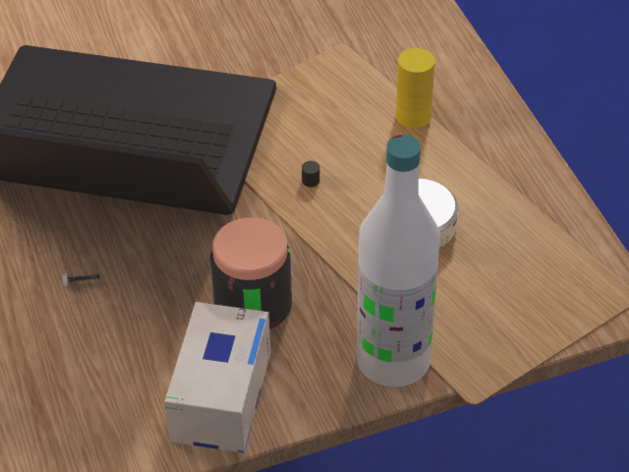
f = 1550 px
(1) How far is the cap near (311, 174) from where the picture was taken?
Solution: 1.74 meters
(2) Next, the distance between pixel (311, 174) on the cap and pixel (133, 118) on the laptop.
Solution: 0.23 meters
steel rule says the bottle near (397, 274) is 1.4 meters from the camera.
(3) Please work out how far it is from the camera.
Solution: 1.4 meters
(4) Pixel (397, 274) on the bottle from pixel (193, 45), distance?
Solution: 0.59 meters
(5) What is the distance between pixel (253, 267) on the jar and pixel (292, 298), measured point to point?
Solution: 0.11 meters
